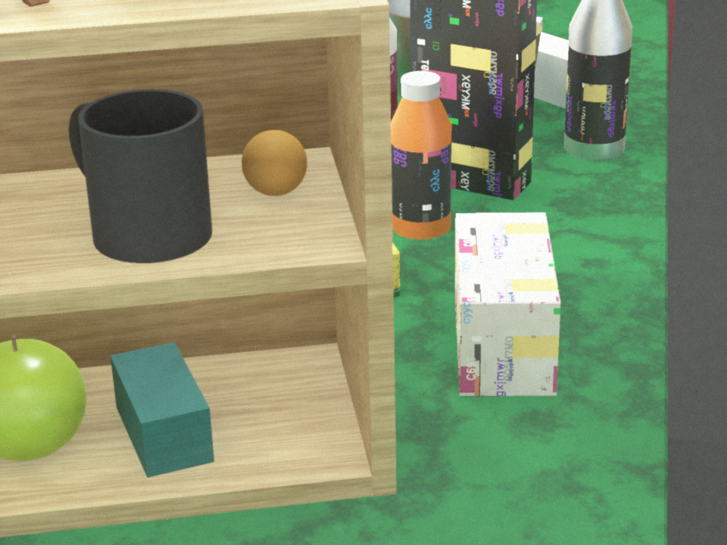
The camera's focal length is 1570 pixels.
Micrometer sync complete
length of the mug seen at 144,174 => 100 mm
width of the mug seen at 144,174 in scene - 65 mm.
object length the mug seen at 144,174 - 100 mm.
